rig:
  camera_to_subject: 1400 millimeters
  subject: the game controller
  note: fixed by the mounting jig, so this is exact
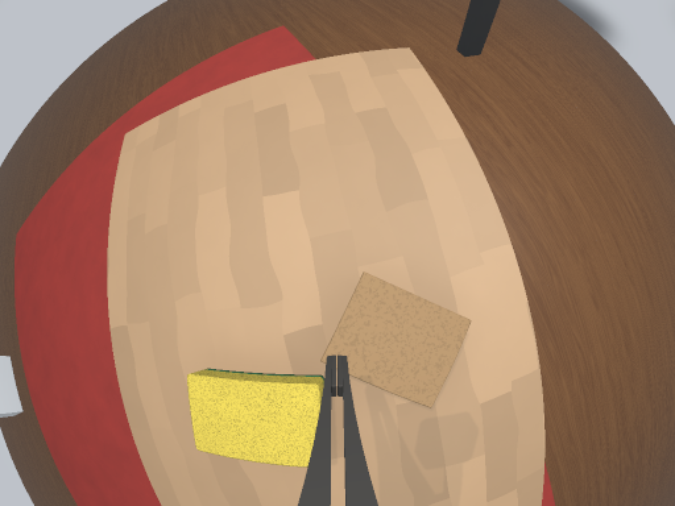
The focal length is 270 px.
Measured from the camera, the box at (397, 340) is 179 millimeters away.
